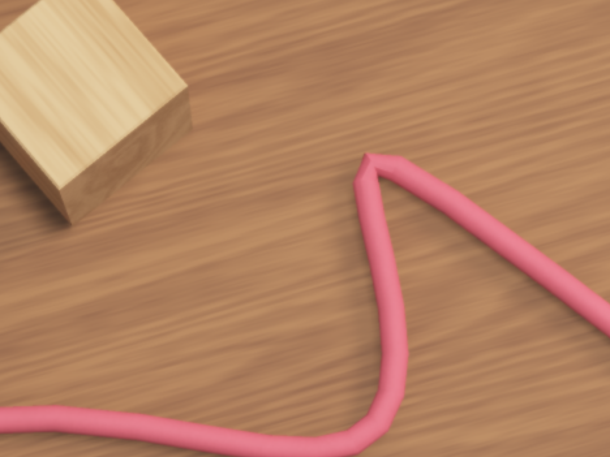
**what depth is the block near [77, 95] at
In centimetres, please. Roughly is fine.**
40

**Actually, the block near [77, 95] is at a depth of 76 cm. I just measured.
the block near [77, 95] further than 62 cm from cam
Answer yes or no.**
yes

